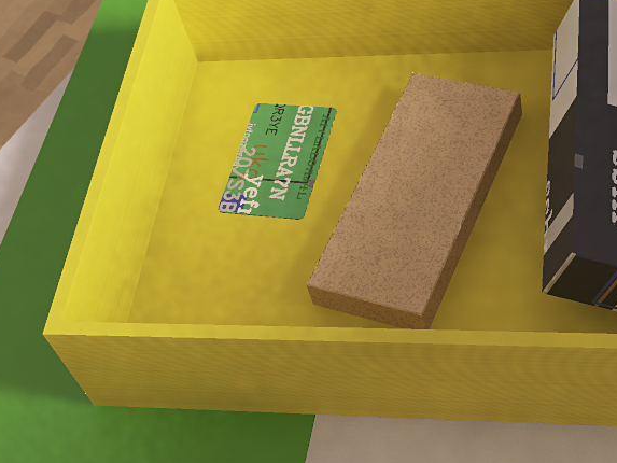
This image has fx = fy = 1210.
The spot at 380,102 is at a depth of 29.4 in.
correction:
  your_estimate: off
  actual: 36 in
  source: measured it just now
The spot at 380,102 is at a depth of 36 in.
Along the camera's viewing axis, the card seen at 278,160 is 35.4 in out.
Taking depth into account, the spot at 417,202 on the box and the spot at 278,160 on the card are 5.1 in apart.
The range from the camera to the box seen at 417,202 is 32.3 in.
